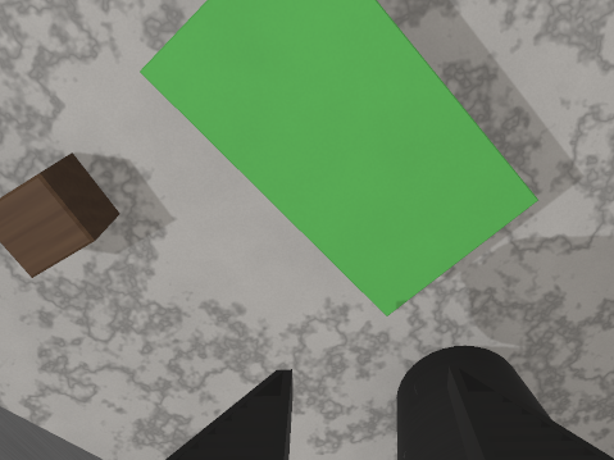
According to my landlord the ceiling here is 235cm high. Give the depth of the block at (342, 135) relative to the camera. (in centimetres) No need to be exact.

15

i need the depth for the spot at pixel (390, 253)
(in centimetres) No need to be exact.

17

